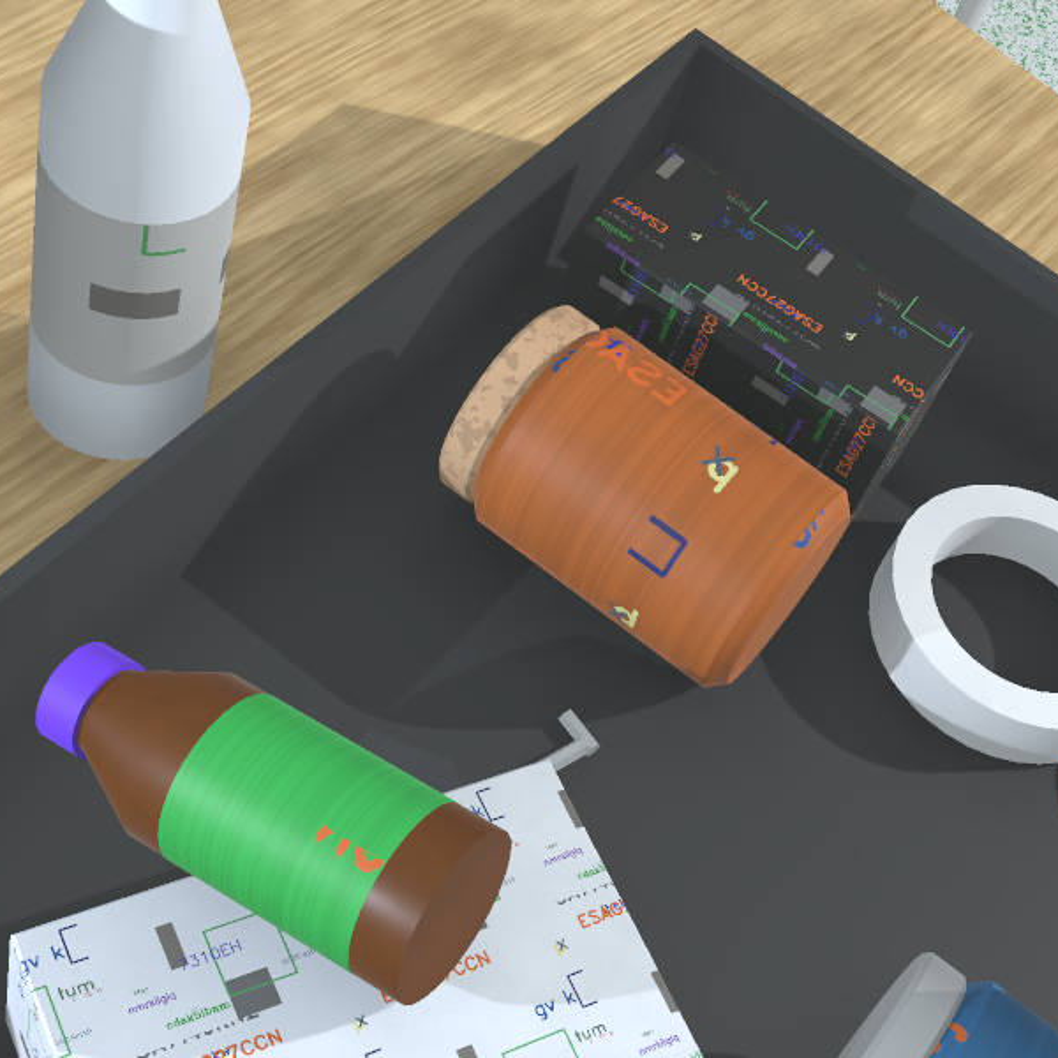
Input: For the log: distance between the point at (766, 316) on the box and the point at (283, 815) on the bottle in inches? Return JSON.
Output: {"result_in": 10.7}
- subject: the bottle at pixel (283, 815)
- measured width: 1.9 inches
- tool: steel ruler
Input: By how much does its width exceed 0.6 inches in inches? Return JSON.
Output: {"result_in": 1.3}
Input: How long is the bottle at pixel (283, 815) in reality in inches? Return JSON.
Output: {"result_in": 5.1}
